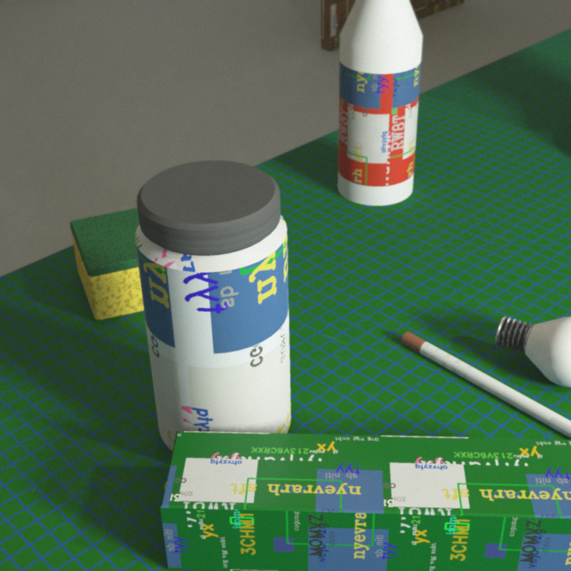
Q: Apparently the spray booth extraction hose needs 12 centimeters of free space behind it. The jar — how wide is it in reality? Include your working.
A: Depth ≈ 41.3 cm
Endpoints: (144, 311), (288, 293)
Size in pixels = sqrt((288 - 144)^2 + (311 - 293)^2) = 145 px
Focal length ≈ 940 px
Real size = depth * size in pixels / focal length = 41.3 * 145 / 940 = 6.4 cm
